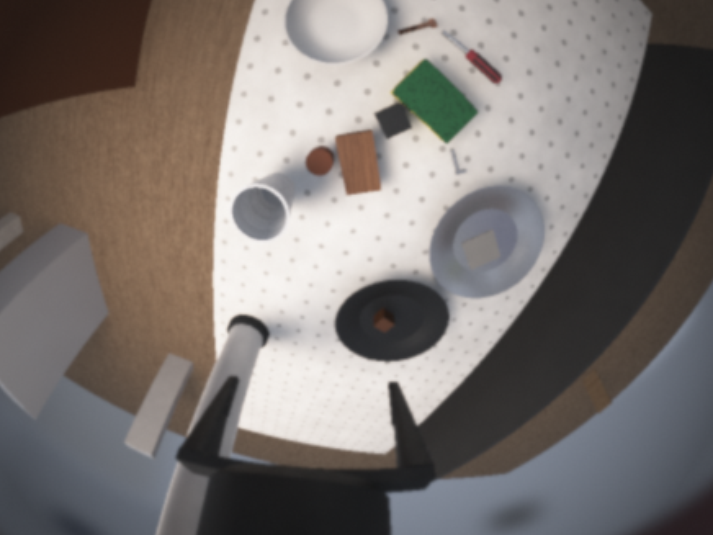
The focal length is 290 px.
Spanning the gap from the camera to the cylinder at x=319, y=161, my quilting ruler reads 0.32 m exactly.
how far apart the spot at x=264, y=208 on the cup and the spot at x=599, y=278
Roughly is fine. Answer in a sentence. From the spot at x=264, y=208 on the cup to the spot at x=599, y=278 it is 0.56 m.
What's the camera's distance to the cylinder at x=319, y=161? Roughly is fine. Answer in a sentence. Measured from the camera, the cylinder at x=319, y=161 is 0.32 m away.
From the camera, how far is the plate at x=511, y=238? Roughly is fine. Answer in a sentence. Seen from the camera, the plate at x=511, y=238 lies at a depth of 0.39 m.
